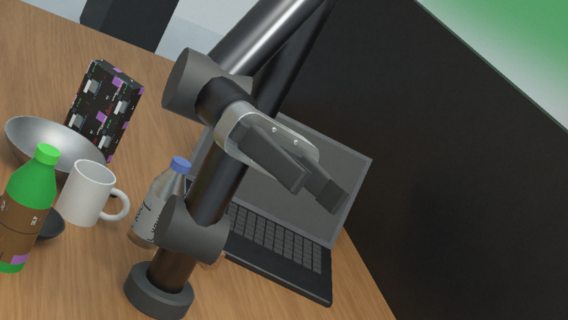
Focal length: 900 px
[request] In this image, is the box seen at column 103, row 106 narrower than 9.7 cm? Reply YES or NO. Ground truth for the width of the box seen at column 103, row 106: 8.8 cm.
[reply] YES
